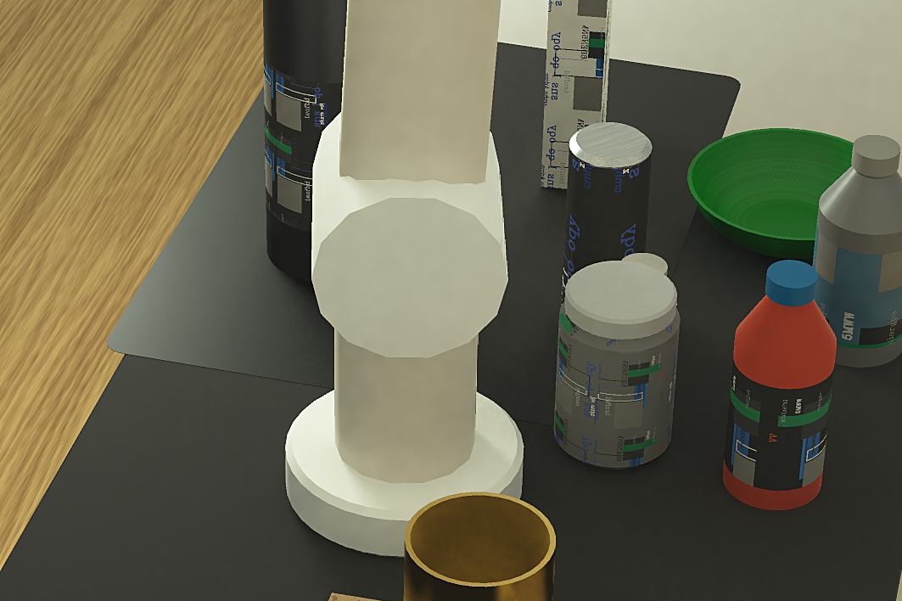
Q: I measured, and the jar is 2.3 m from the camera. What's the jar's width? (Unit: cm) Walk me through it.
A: Depth ≈ 230.0 cm (as stated)
Opposite edges: (556, 360), (676, 369)
Apparent size = √((676 - 556)² + (369 - 360)²) = 120 px
Focal length ≈ 3100 px
Real size = depth × apparent size / focal length = 230.0 × 120 / 3100 = 8.9 cm
